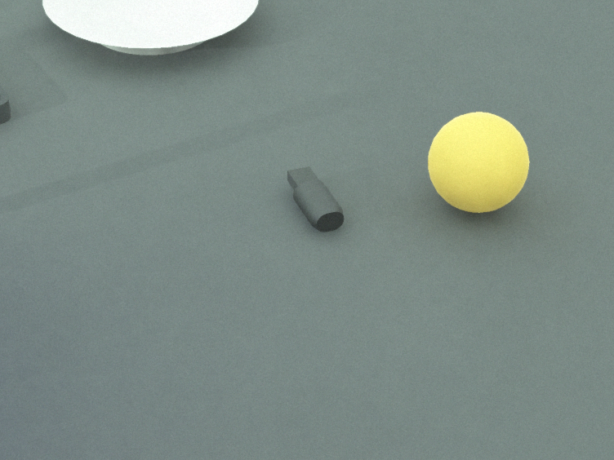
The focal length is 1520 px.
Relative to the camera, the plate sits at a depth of 103cm.
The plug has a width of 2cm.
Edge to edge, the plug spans 2cm.
